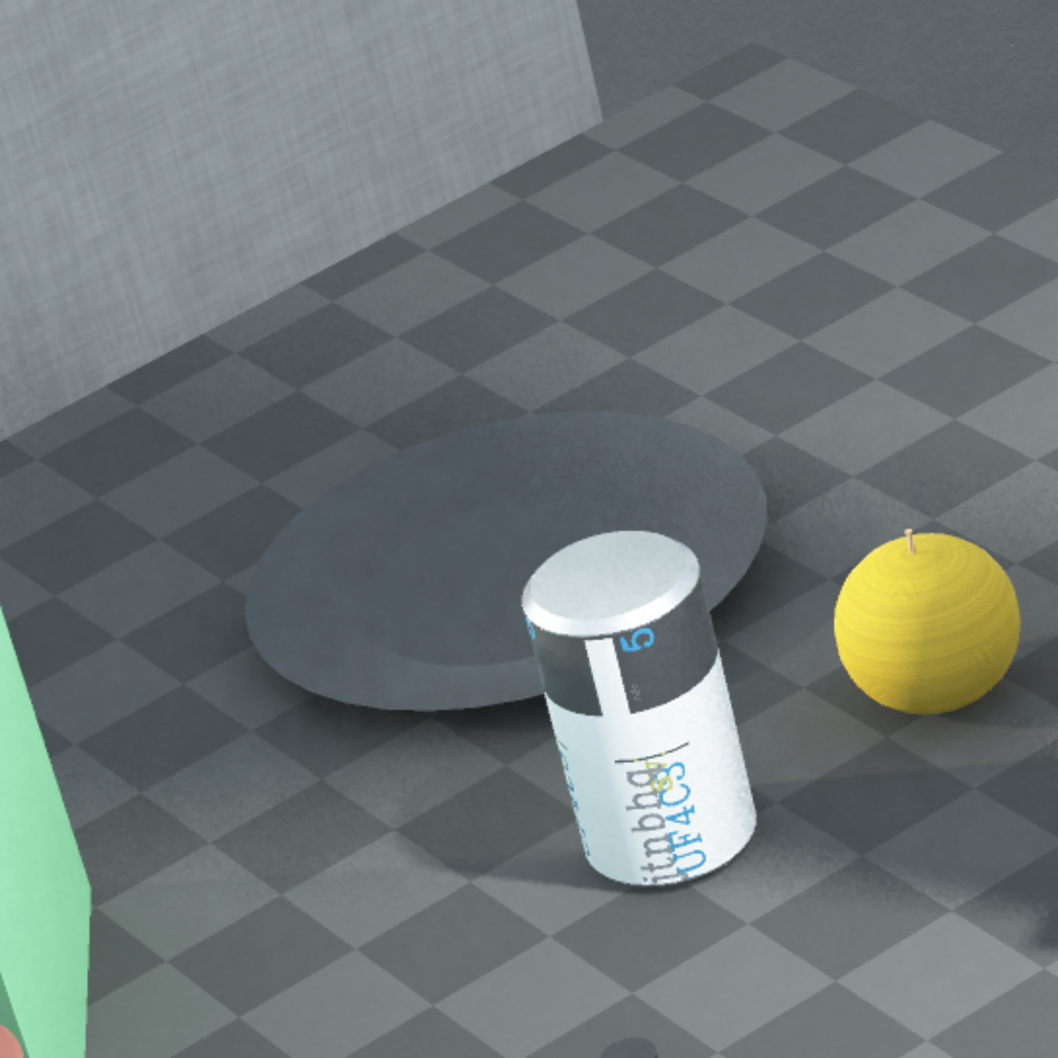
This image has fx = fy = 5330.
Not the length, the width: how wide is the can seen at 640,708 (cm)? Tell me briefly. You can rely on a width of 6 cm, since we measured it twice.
6 cm

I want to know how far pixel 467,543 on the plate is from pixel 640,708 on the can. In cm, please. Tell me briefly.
I get 27 cm.

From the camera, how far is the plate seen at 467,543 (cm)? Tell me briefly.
207 cm from the camera.

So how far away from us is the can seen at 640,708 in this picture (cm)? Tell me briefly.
Depth: 181 cm.

